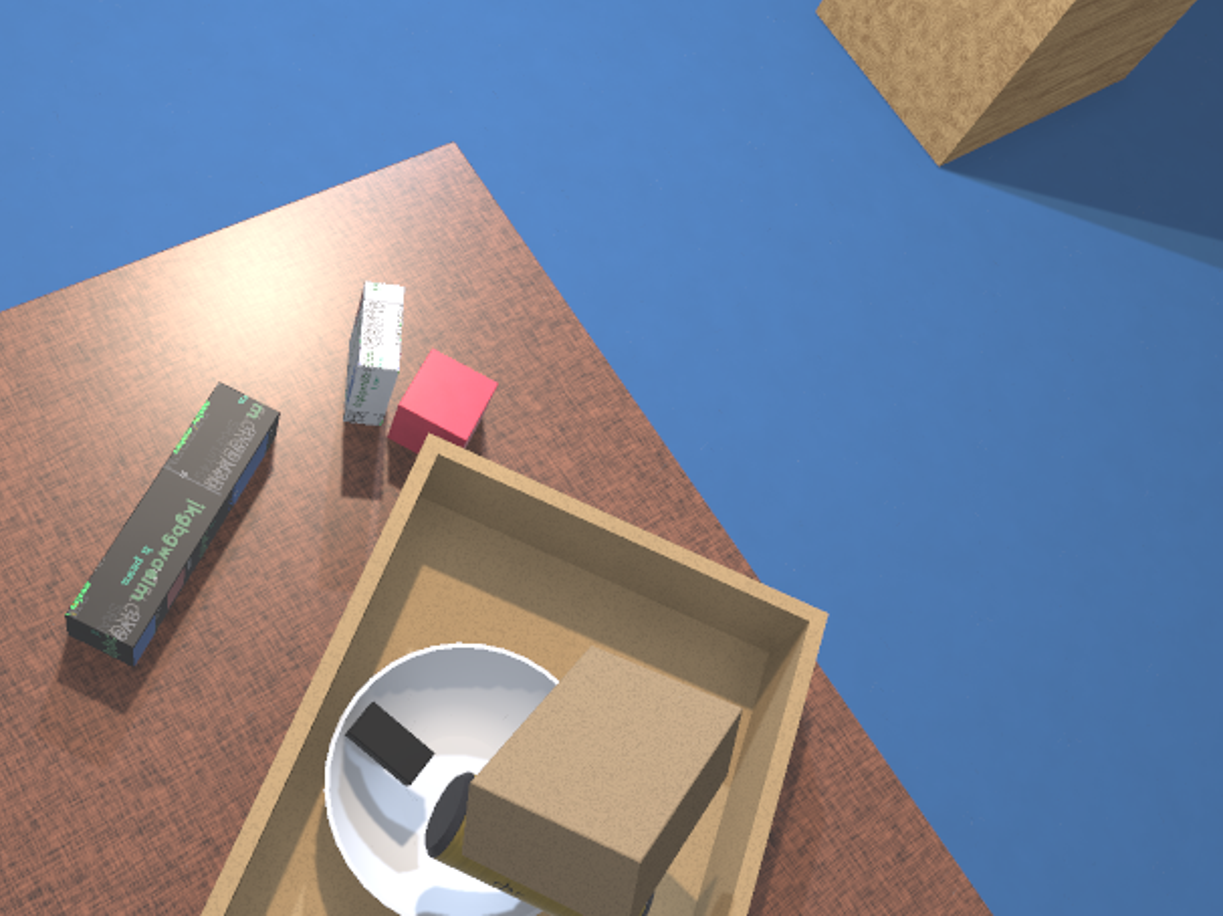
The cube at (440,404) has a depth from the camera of 97.6 cm.
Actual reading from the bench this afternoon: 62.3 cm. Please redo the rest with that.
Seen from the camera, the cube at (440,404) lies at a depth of 62.3 cm.
